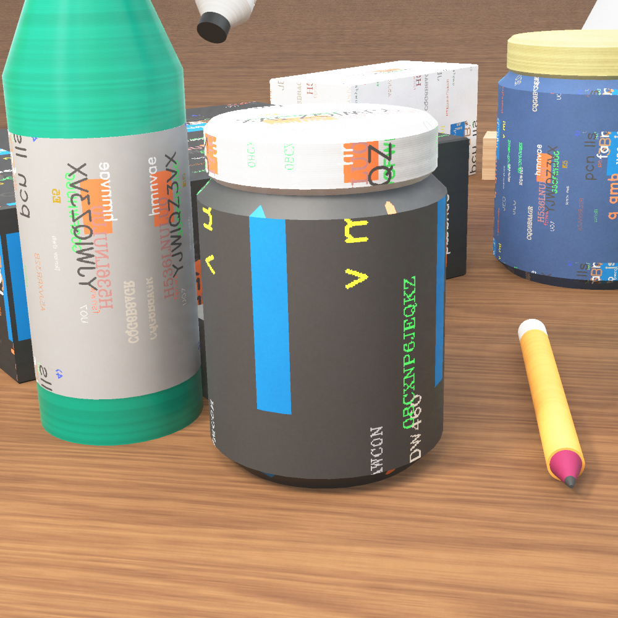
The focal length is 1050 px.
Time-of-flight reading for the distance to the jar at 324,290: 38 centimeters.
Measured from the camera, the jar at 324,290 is 38 centimeters away.
